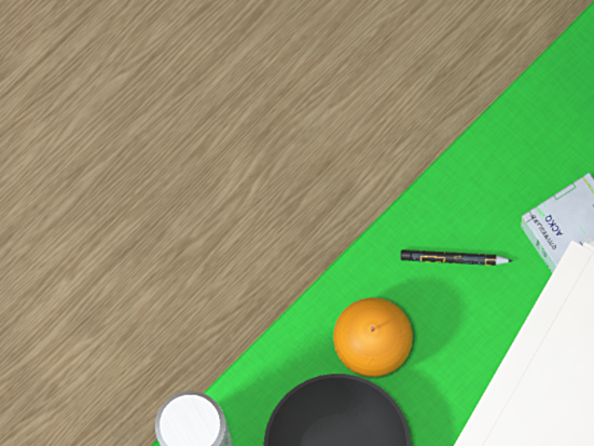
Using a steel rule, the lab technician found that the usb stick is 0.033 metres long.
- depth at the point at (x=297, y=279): 3.88 metres
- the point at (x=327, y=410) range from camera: 3.06 metres
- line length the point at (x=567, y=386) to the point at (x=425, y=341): 0.35 metres
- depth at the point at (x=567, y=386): 2.74 metres
